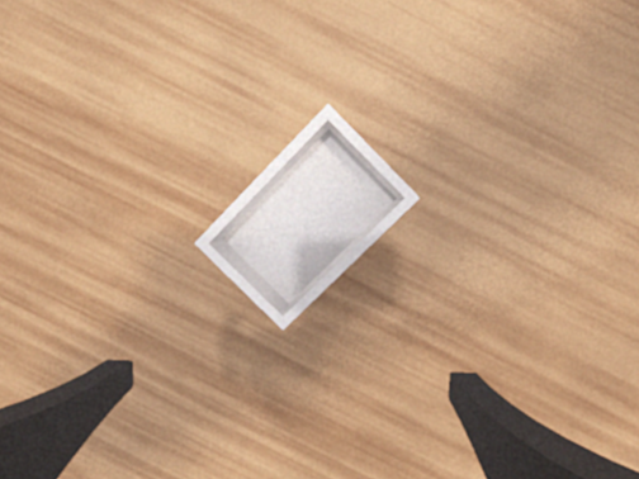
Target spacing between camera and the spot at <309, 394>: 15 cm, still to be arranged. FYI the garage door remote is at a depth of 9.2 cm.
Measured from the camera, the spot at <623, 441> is 20.5 cm away.
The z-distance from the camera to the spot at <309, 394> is 21 cm.
